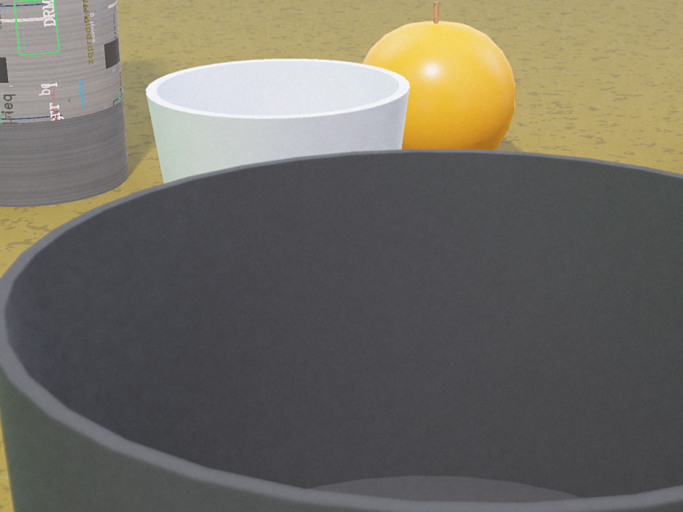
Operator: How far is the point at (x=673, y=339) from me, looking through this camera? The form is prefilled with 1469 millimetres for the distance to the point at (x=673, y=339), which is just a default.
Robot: 303 millimetres
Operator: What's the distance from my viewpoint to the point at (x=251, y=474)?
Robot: 328 millimetres
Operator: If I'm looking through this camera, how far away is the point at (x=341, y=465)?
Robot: 339 millimetres
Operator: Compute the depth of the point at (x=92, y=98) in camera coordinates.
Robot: 580 millimetres
